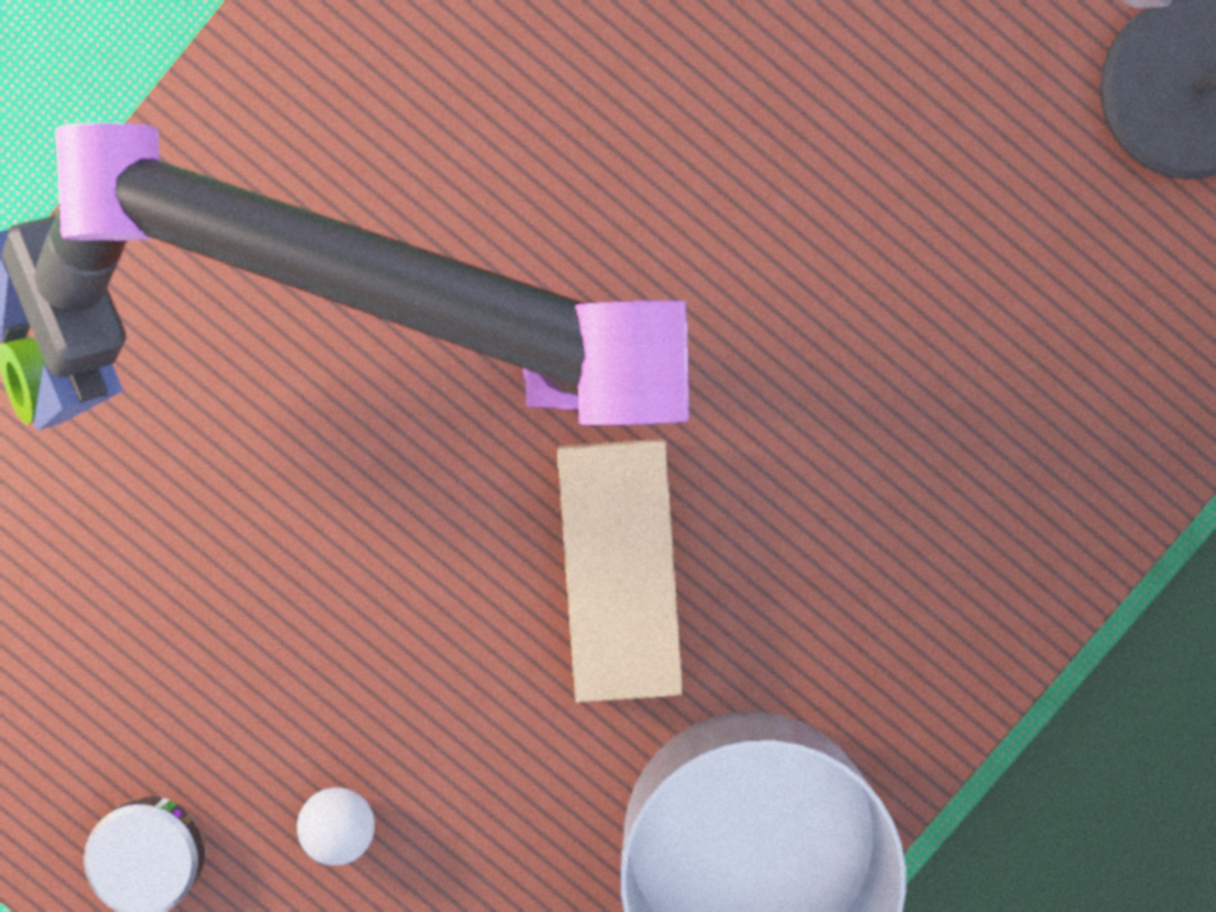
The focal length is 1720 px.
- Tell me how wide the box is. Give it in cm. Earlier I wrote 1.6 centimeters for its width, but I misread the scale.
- 7.7 centimeters
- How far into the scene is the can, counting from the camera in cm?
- 128.8 centimeters
